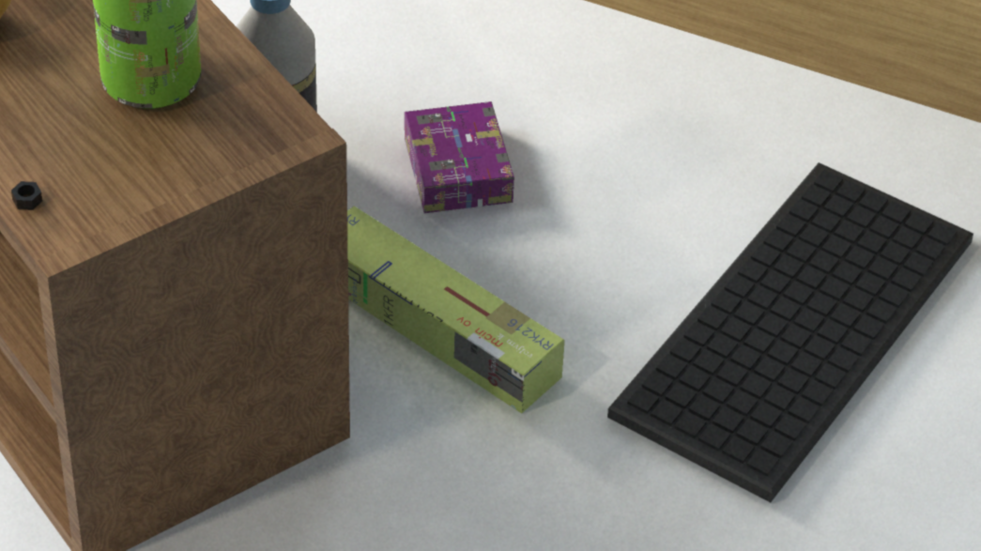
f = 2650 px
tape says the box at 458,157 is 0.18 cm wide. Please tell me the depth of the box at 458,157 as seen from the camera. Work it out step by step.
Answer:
0.18 cm can't be right, so I'll go by the picture.
Actual span ≈ 7.3 cm
Edges: (411, 163), (506, 151)
Apparent span = √((506 - 411)² + (163 - 151)²) = 96 px
Depth = focal length × actual span / apparent span = 2650 × 7.3 / 96 = 201.5 cm
